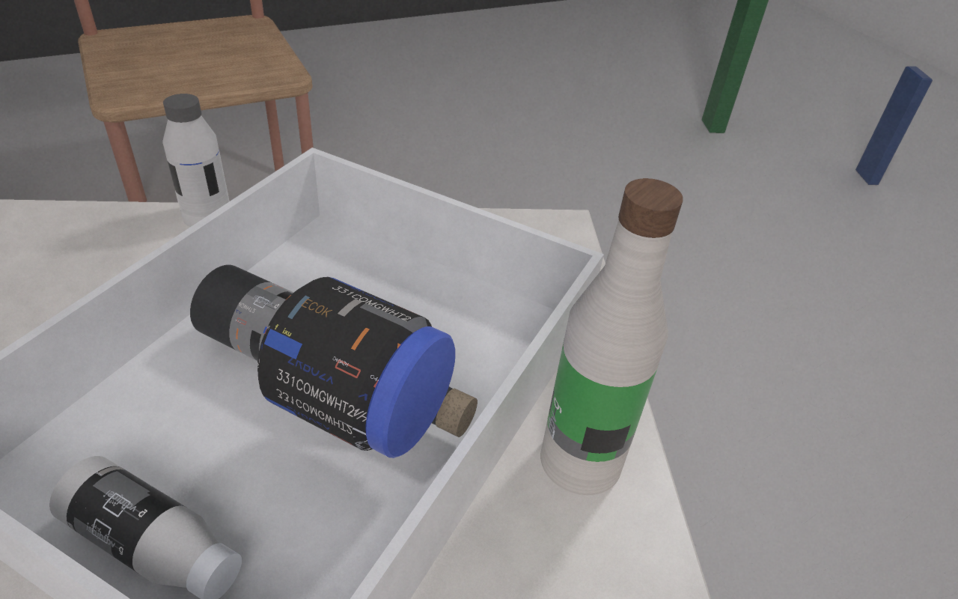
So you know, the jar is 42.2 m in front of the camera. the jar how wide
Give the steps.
42.2 m can't be right, so I'll go by the picture.
Depth ≈ 42.2 cm
Opposite edges: (322, 429), (386, 301)
Apparent size = sqrt((386 - 322)^2 + (429 - 301)^2) = 143 px
Focal length ≈ 700 px
Physical size = depth * apparent size / focal length = 42.2 * 143 / 700 = 8.6 cm
